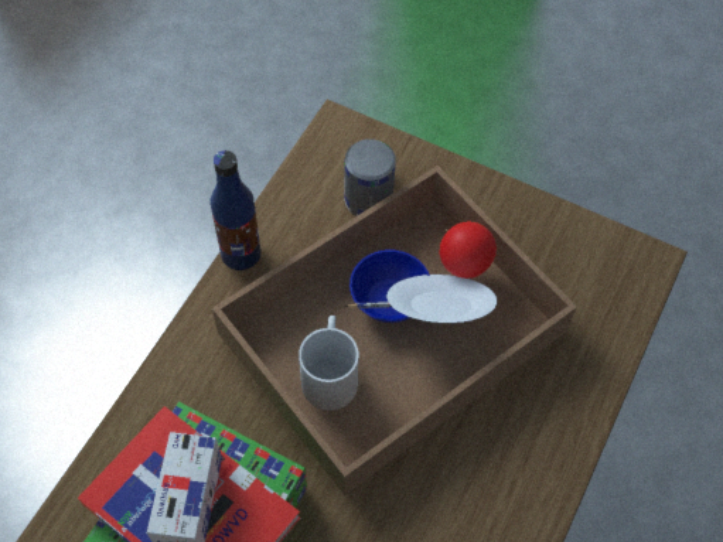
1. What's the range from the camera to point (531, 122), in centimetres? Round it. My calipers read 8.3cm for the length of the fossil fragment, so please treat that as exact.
About 270cm from the camera.
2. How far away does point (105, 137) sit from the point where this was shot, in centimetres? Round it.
Close to 265cm.
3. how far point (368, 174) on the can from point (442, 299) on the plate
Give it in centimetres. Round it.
I'd say 21cm.
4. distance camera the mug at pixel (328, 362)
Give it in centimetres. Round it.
Maybe 140cm.
